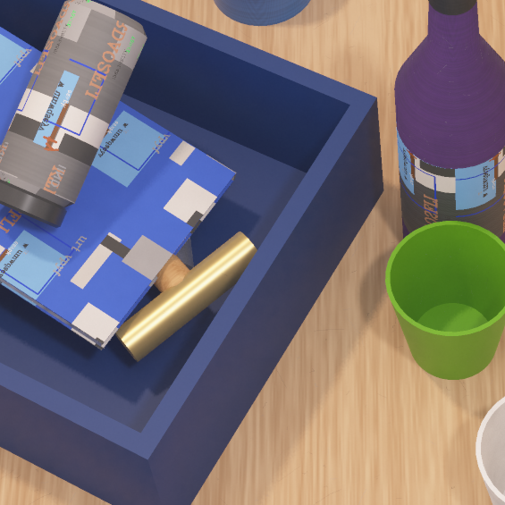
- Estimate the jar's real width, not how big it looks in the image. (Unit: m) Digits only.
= 0.06
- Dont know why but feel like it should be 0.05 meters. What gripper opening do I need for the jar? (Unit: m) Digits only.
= 0.06
